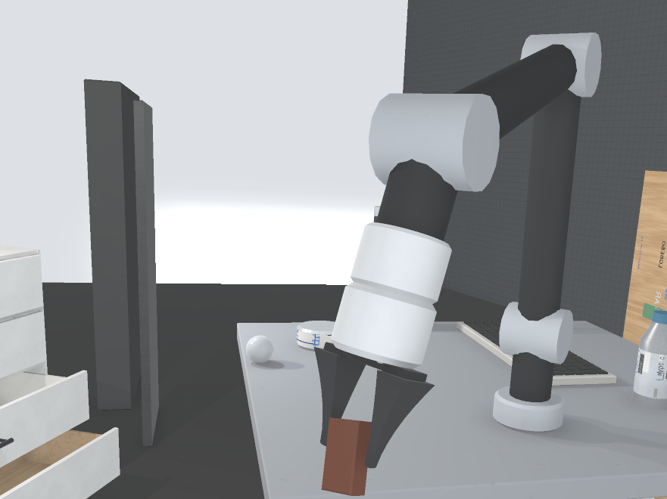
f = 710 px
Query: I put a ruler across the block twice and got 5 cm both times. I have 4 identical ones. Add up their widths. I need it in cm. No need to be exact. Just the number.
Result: 20
